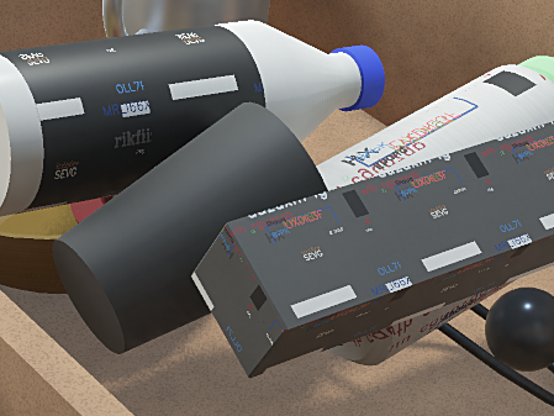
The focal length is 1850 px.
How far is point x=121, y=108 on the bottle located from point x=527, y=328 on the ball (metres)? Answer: Approximately 0.221 metres.
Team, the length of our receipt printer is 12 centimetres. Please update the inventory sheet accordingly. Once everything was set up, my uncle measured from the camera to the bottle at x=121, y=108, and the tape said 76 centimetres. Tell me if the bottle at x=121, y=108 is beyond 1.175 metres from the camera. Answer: no
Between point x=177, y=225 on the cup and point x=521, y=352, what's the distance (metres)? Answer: It comes to 0.207 metres.
